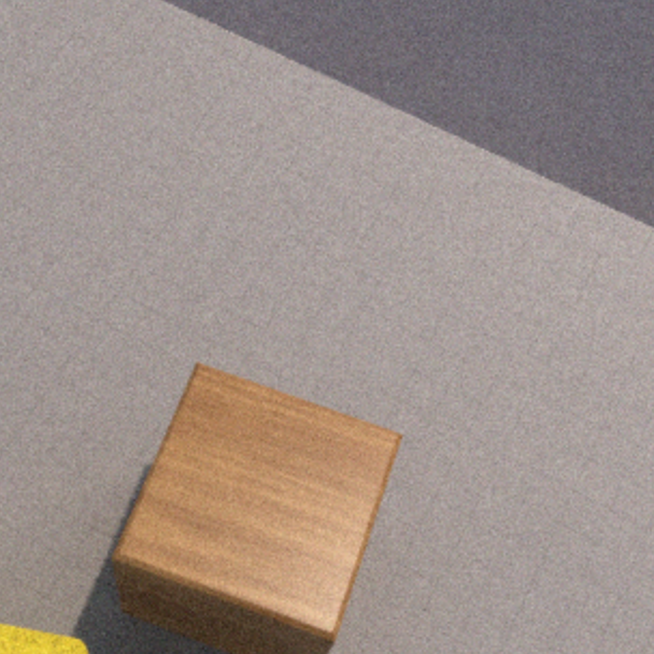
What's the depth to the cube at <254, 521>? About 234 mm.
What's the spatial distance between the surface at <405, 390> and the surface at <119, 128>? That's roughly 123 mm.
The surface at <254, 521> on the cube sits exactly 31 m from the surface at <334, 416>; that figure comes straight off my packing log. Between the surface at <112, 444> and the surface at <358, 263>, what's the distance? Roughly 92 mm in a straight line.
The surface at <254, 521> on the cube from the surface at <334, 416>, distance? Roughly 31 mm. The 31 m figure must have the wrong number or unit.
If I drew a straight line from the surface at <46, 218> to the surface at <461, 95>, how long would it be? Somewhere around 586 mm.
